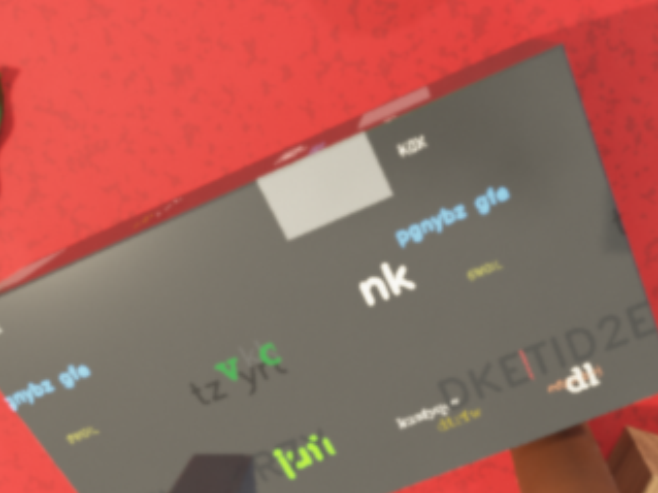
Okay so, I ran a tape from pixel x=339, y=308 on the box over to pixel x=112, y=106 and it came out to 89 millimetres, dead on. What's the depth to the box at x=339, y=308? 170 millimetres.
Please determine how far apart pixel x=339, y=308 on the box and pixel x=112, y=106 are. 89 millimetres.
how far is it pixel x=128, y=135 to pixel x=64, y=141 18 millimetres.
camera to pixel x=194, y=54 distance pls 198 millimetres.
